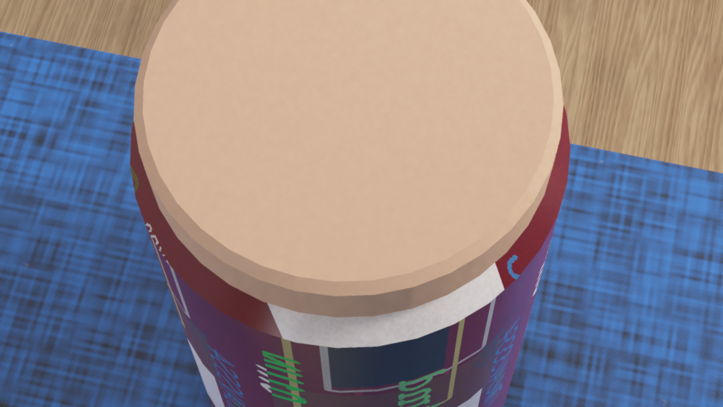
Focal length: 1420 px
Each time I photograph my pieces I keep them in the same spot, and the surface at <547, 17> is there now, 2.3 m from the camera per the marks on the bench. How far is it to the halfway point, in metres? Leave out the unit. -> 1.15
